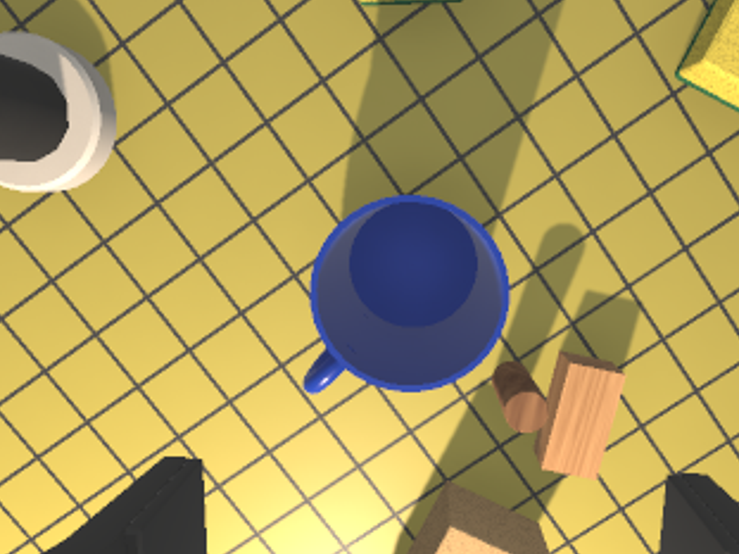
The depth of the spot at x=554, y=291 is 340 mm.
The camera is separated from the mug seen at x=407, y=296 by 346 mm.
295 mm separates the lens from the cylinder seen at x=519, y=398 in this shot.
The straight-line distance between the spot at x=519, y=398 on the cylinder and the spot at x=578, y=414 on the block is 56 mm.
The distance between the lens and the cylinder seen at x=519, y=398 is 295 mm.
